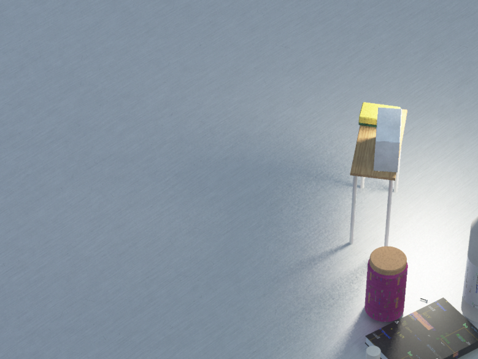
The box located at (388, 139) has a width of 0.05 m.
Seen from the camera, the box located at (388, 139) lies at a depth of 3.8 m.
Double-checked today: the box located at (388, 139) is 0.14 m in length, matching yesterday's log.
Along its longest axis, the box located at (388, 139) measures 0.14 m.
